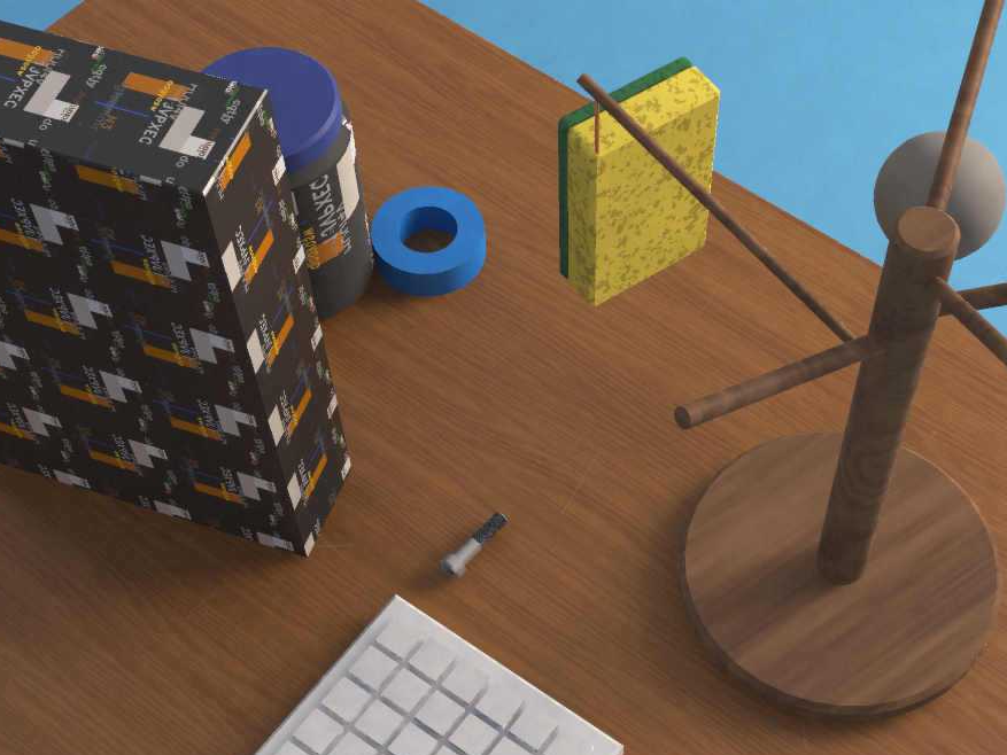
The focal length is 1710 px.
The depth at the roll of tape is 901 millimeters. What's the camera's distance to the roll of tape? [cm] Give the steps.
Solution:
Distance from the camera ≈ 90.1 cm (given)
Answer: 90.1 cm
